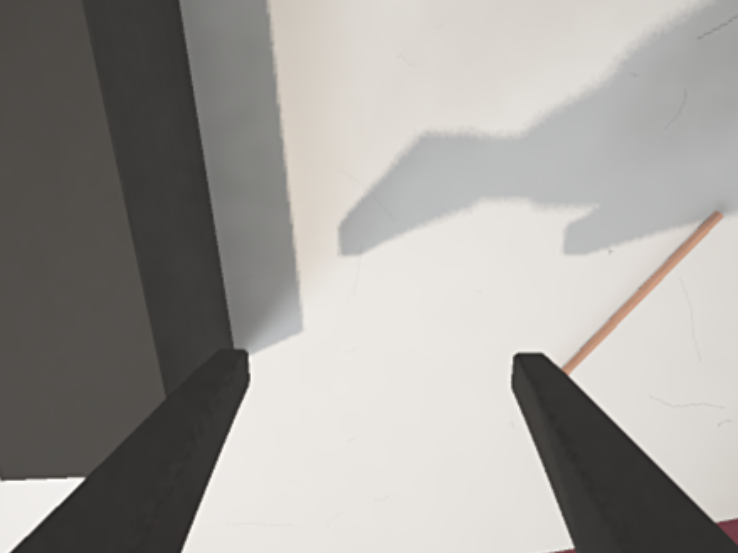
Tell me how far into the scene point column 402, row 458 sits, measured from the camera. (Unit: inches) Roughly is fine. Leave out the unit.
9
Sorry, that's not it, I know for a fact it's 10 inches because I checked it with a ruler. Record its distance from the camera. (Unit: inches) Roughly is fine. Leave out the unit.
10
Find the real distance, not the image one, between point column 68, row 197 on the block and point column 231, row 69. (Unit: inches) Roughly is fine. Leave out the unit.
3
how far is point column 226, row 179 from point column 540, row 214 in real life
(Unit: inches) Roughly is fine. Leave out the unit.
5
